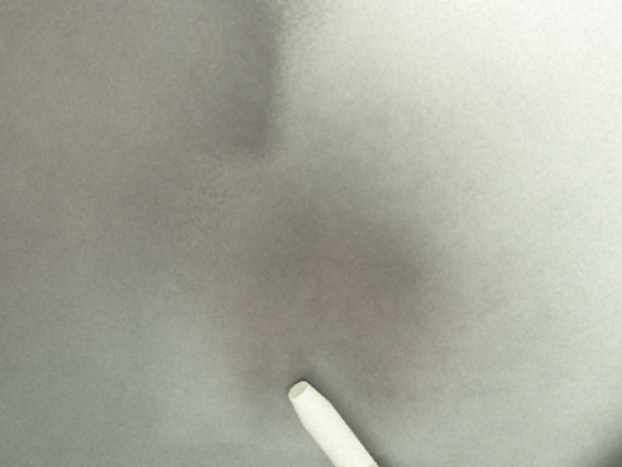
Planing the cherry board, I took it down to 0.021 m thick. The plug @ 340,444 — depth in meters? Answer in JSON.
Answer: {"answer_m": 0.143}
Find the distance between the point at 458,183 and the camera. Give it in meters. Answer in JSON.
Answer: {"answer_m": 0.125}
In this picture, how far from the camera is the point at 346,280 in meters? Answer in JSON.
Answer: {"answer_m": 0.135}
